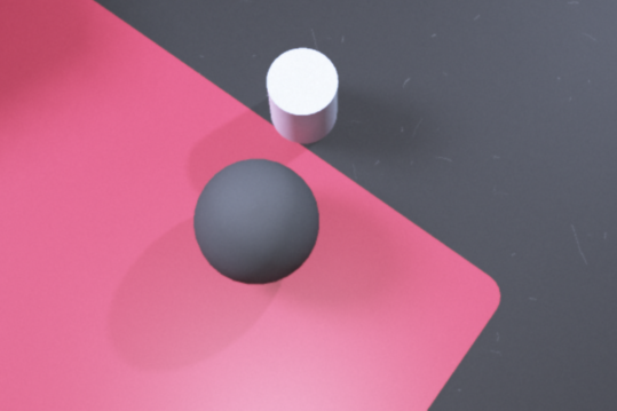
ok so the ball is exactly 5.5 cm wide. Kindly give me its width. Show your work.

Physical size ≈ 5.5 cm (given)
There's nothing to calculate: the width is 5.5 cm.
